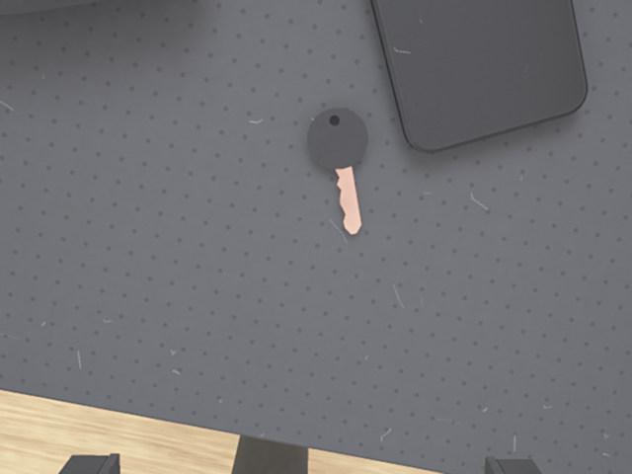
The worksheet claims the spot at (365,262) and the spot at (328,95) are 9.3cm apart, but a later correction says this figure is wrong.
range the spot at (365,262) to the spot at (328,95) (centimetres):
6.7
